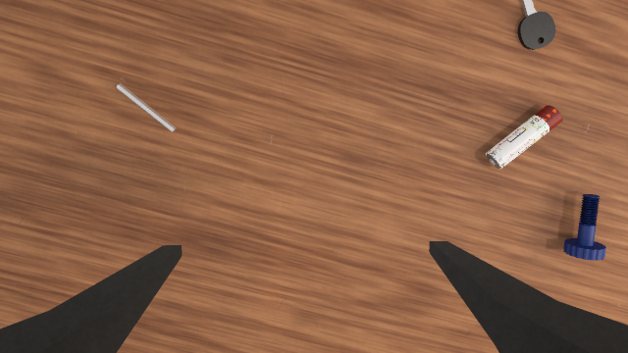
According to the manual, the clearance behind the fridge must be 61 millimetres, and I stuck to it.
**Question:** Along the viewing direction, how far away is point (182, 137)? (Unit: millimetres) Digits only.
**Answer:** 267

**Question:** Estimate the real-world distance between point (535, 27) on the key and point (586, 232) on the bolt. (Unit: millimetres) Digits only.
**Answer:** 141

